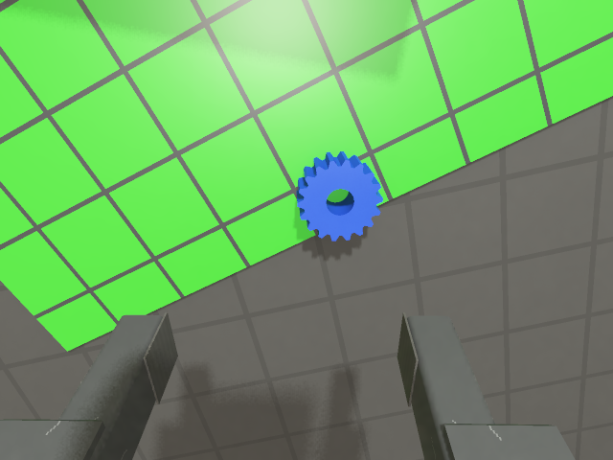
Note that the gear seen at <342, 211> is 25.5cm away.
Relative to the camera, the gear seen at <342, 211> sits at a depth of 25.5cm.
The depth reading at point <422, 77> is 24.2cm.
